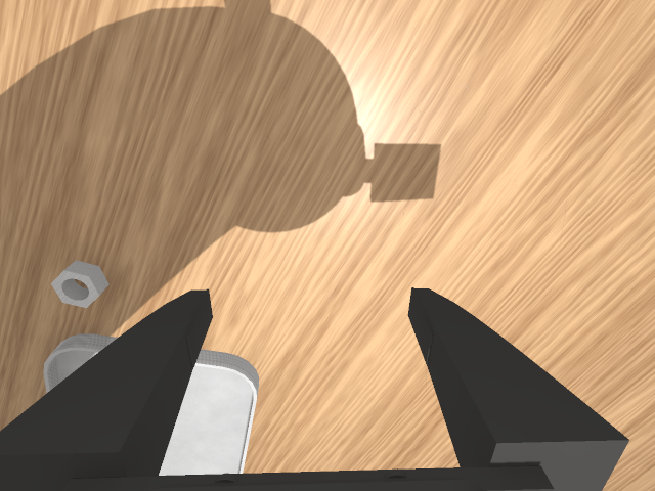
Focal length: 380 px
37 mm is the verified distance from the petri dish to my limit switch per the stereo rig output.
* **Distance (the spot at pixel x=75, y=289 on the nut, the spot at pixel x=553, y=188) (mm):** 318
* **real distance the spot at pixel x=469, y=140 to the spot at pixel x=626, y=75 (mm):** 90
